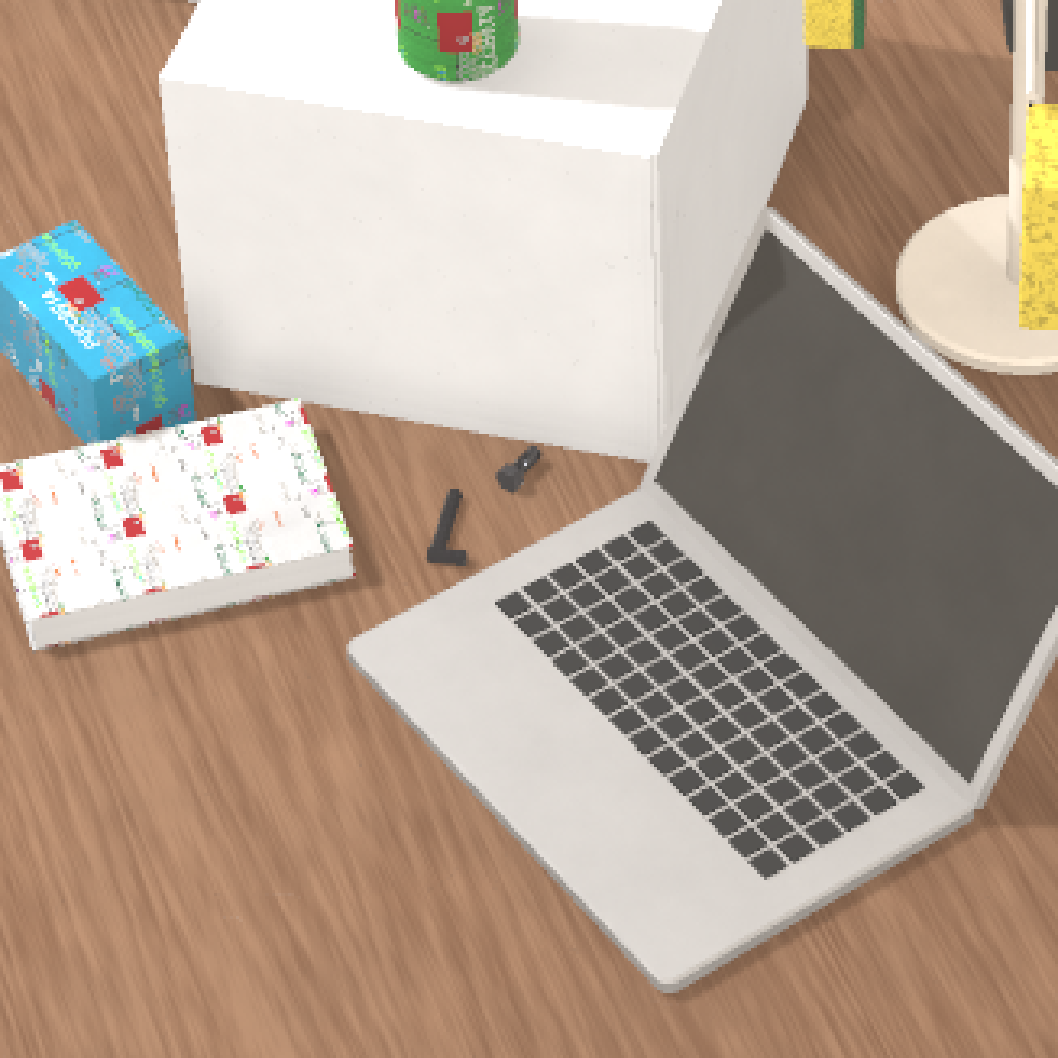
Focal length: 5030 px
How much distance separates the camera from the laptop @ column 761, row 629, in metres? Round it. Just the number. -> 2.9
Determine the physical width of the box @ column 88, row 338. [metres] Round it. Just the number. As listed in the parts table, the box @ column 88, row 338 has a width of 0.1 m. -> 0.1
